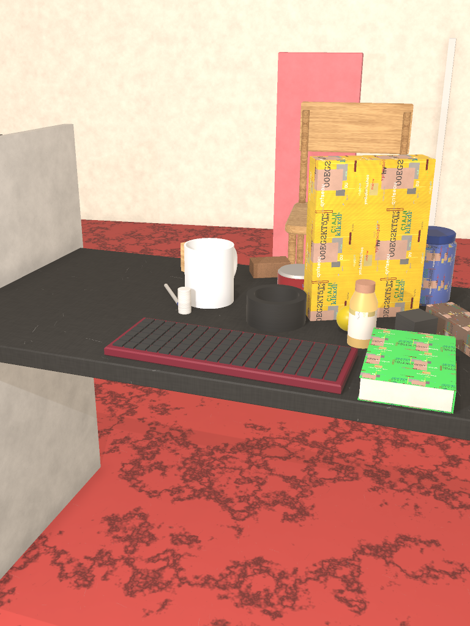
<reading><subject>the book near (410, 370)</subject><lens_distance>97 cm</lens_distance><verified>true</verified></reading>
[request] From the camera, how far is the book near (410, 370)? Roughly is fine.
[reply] Seen from the camera, the book near (410, 370) lies at a depth of 97 cm.
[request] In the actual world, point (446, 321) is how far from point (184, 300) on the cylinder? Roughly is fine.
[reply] Measured point to point, point (184, 300) on the cylinder and point (446, 321) are 47 cm apart.
